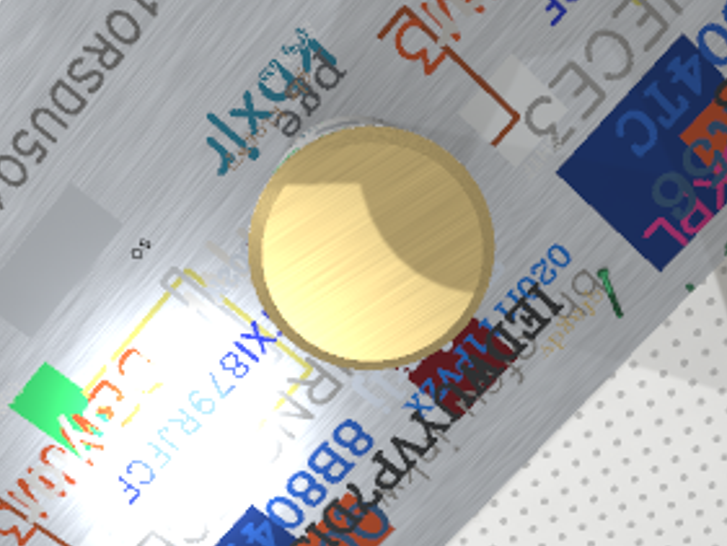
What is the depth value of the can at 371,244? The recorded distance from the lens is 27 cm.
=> 27 cm
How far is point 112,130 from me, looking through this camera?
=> ~40.6 cm
